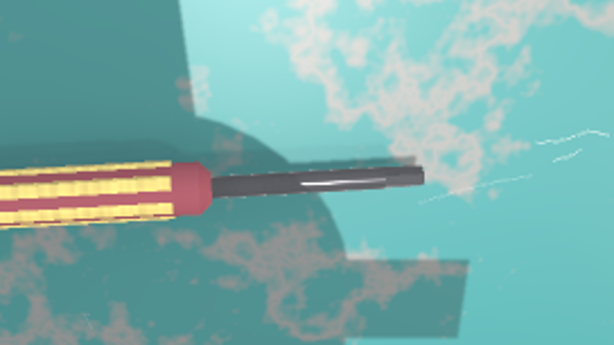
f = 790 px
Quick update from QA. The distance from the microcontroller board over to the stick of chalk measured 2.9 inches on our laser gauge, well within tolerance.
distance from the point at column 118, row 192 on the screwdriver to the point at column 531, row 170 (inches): 4
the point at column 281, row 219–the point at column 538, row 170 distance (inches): 3
